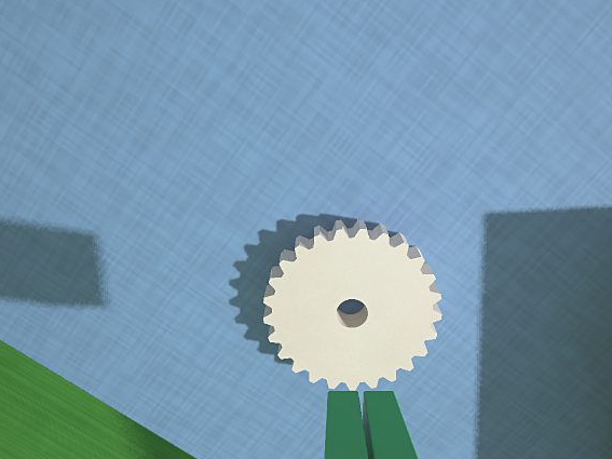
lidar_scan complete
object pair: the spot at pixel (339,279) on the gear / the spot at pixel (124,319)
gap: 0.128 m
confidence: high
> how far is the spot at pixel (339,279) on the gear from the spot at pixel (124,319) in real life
The distance from the spot at pixel (339,279) on the gear to the spot at pixel (124,319) is 0.128 m.
